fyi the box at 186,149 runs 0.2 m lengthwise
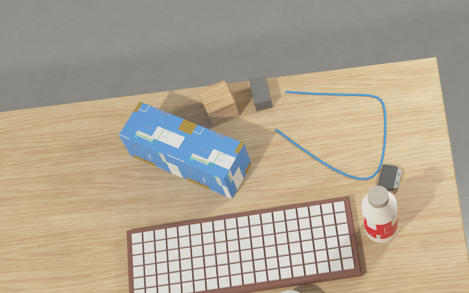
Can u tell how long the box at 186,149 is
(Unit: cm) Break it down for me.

True size = 20.0 cm (your figure)
No estimate is needed, so the answer is 20.0 cm.
